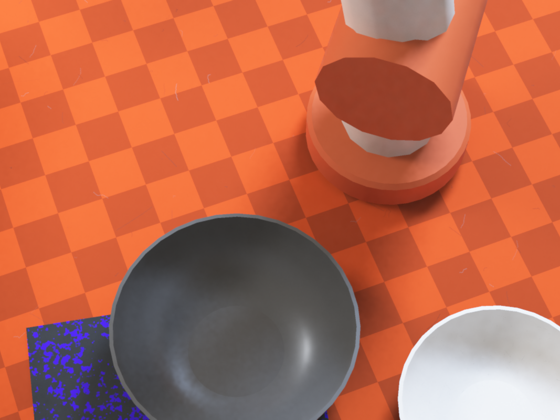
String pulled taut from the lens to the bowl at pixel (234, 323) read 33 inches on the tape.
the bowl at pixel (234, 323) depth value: 33 inches
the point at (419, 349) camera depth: 31 inches
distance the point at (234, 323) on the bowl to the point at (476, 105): 10 inches
